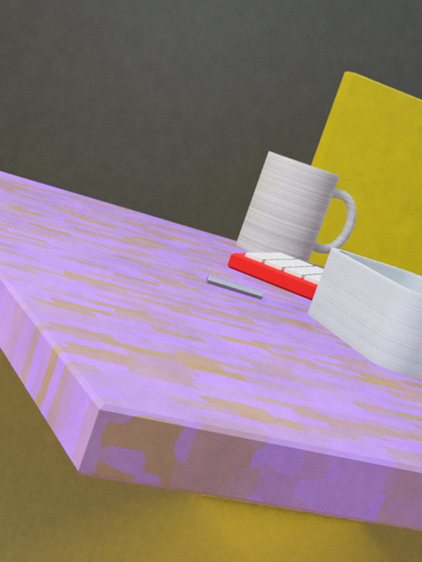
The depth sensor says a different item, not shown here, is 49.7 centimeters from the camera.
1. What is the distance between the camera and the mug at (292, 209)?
Estimated at 107.7 centimeters.
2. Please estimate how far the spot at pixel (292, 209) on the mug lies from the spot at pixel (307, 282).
My estimate is 20.2 centimeters.
